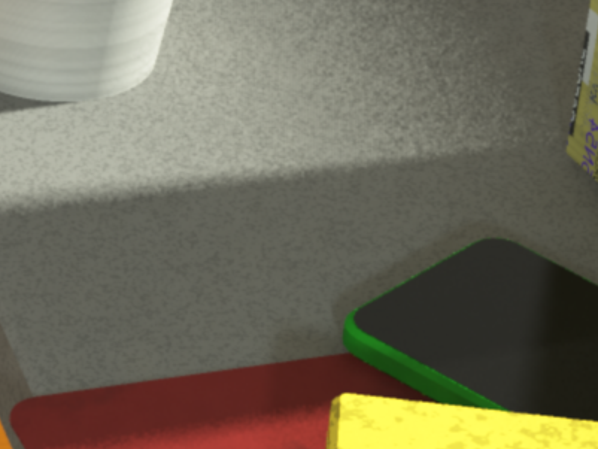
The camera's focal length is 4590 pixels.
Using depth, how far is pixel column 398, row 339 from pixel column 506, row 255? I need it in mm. 53 mm
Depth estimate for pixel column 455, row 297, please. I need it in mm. 1179 mm
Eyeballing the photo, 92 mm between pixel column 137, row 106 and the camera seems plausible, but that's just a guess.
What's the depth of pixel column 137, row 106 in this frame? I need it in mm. 1262 mm
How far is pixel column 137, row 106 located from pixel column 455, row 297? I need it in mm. 129 mm
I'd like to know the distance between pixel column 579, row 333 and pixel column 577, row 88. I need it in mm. 104 mm
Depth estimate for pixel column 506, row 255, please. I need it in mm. 1200 mm
